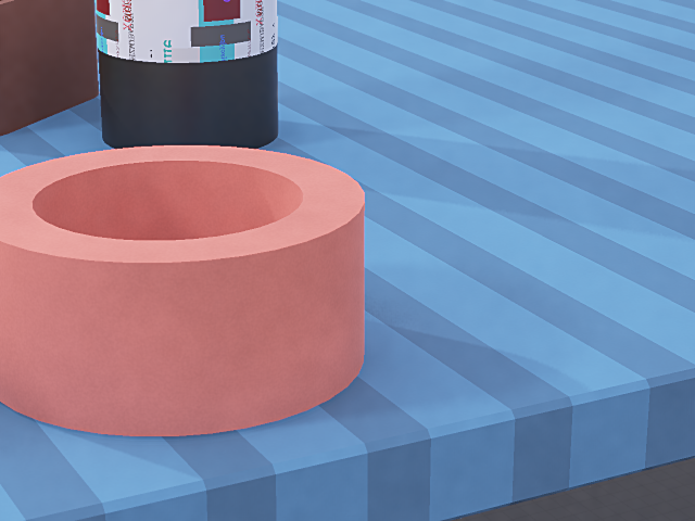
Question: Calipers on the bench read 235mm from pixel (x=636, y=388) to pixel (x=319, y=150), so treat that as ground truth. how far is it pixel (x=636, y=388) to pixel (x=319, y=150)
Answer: It comes to 235mm.

